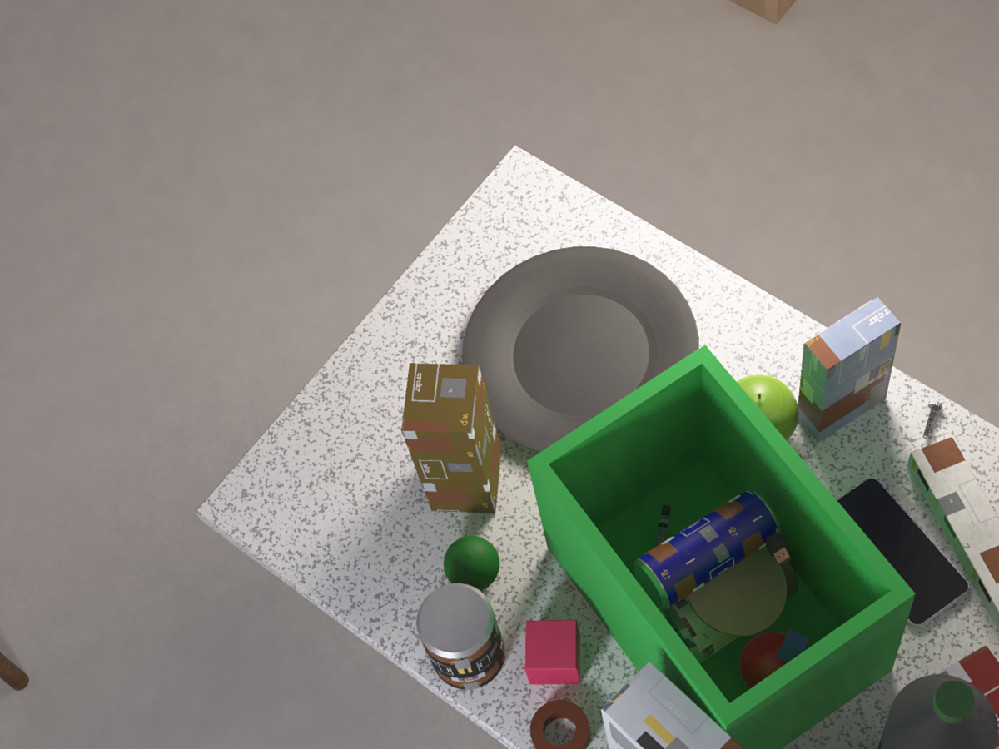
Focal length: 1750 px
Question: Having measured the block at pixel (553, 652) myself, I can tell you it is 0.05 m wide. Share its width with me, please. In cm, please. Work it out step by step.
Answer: Actual size ≈ 5.0 cm (given)
Answer: 5.0 cm
